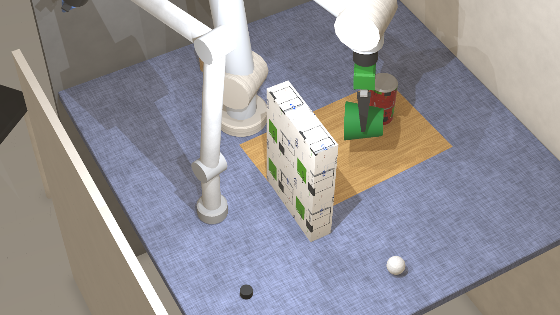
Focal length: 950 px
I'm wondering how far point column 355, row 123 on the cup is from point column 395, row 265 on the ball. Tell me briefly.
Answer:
Close to 0.33 m.
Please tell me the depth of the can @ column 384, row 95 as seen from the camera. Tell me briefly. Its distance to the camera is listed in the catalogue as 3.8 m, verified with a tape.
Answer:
Depth: 3.8 m.
